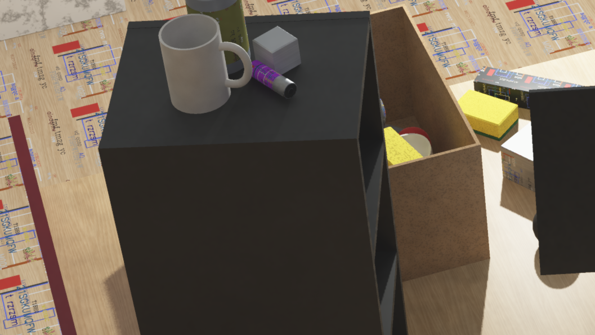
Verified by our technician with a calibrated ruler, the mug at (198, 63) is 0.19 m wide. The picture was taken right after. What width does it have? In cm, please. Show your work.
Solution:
Physical size ~ 19.0 cm (from the question)
So the width is 19.0 cm.
